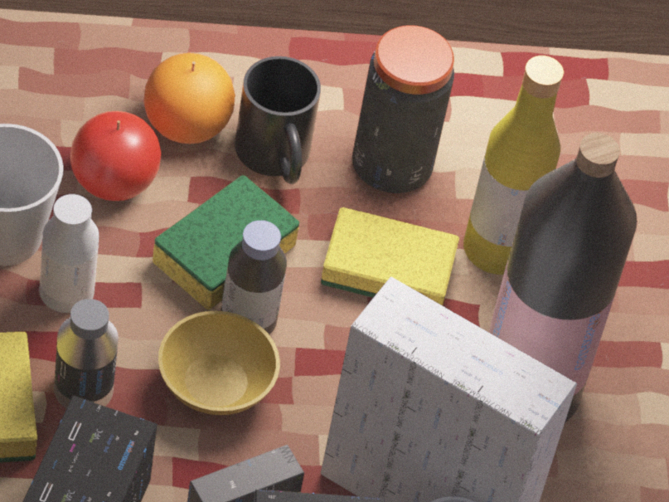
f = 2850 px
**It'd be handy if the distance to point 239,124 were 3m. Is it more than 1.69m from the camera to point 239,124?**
Yes

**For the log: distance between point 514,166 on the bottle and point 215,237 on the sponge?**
0.26m

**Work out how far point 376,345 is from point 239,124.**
0.39m

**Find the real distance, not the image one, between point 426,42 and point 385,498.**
0.39m

